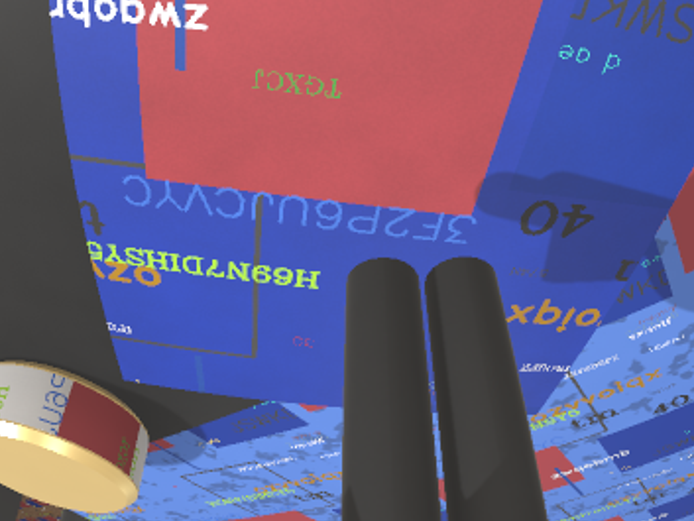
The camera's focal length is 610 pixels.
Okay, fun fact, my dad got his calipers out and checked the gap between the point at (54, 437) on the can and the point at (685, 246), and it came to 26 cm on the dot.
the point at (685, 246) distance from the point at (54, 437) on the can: 26 cm.
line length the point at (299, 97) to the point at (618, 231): 10.2 cm.
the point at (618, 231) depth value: 17 cm.
